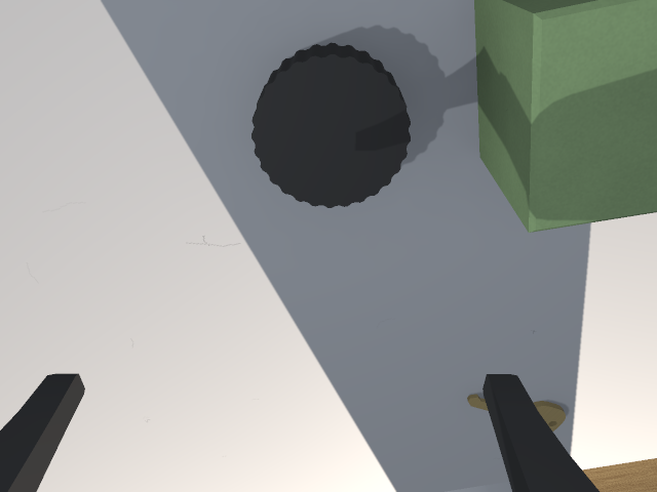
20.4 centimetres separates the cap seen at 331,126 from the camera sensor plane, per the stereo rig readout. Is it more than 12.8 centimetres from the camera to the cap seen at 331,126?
Yes.
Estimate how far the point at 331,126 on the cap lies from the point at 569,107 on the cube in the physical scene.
About 9 centimetres.
